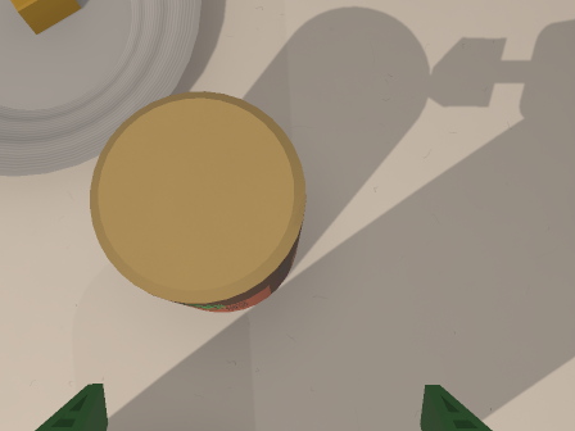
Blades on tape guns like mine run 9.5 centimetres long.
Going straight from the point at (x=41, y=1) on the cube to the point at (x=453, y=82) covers 21 centimetres.
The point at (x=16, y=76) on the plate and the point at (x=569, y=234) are 29 centimetres apart.
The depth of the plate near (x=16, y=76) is 33 centimetres.
